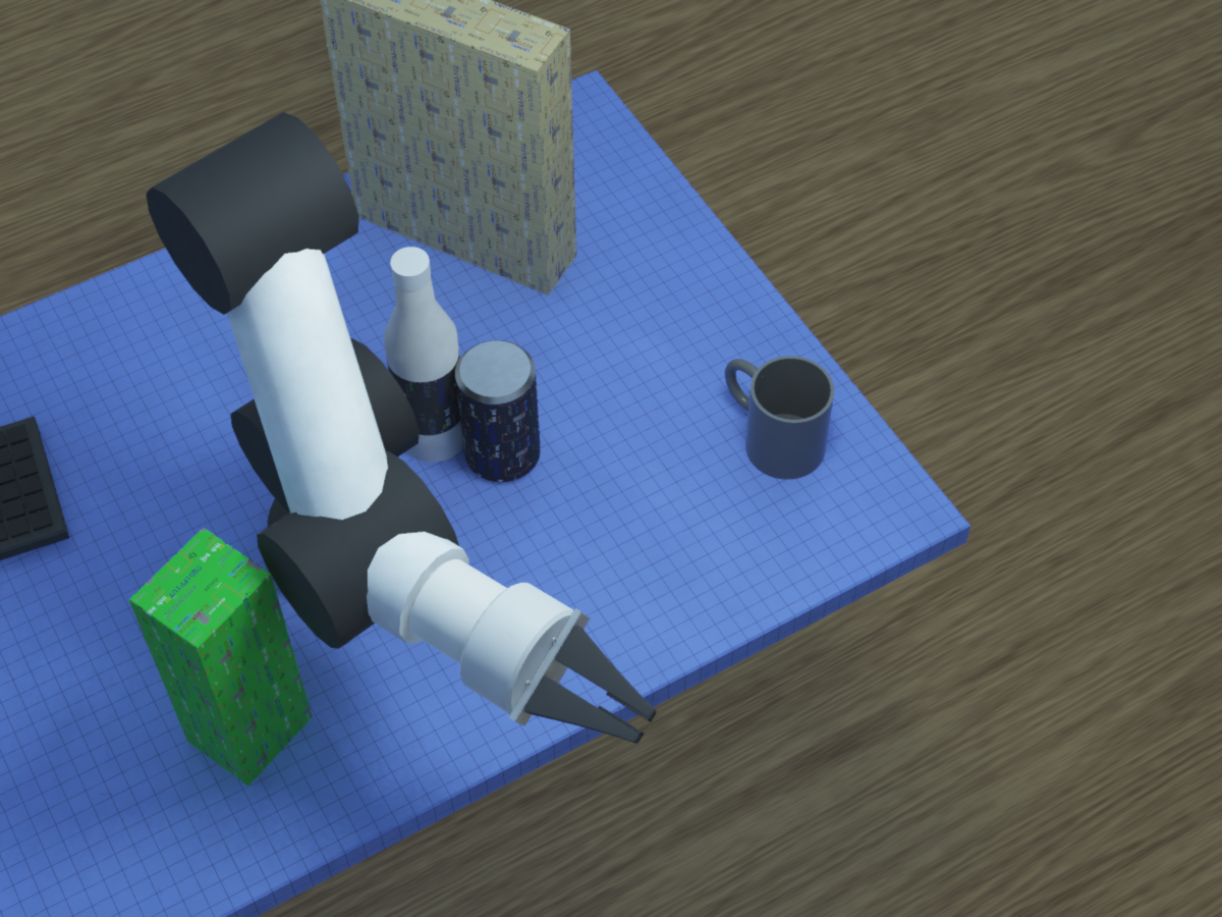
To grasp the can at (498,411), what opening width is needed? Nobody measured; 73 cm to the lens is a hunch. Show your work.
Distance from the camera ≈ 157.9 cm
Opposite edges: (459, 413), (537, 409)
Size in pixels = √((537 − 459)² + (413 − 409)²) = 78 px
Focal length ≈ 1910 px
True size = distance from the camera × size in pixels ÷ focal length = 157.9 × 78 ÷ 1910 = 6.4 cm
